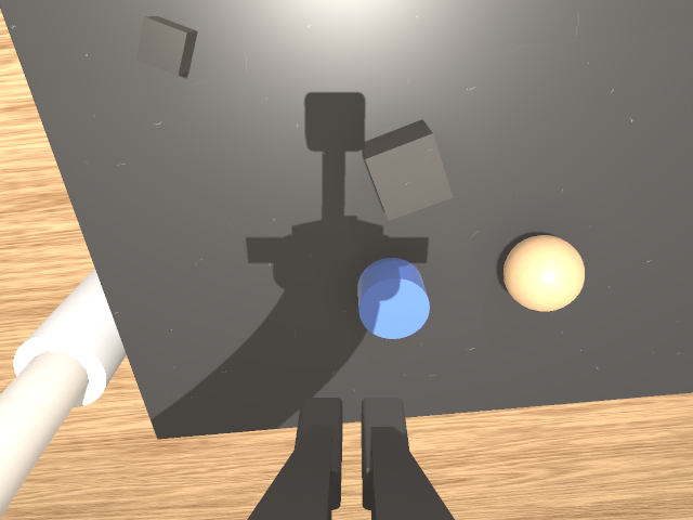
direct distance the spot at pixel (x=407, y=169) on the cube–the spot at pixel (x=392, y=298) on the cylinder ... 0.12 metres
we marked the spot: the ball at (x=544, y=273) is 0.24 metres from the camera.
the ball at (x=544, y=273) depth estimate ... 0.24 metres
